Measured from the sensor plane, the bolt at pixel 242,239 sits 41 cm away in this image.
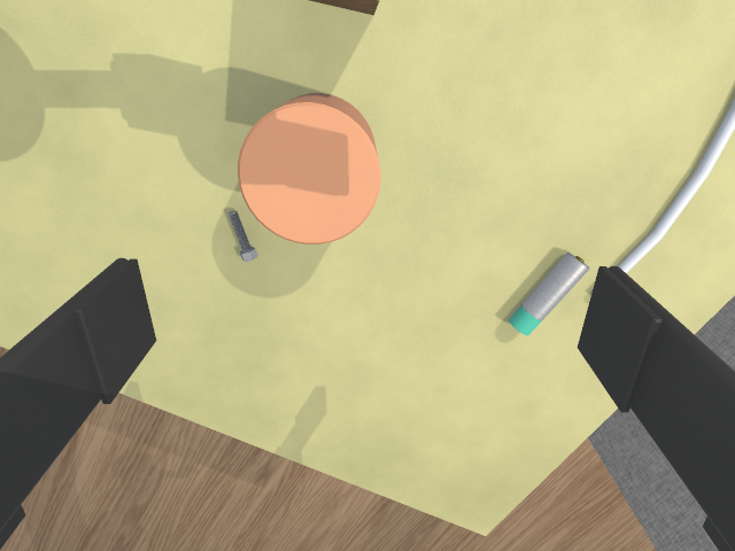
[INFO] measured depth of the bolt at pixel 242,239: 41 cm
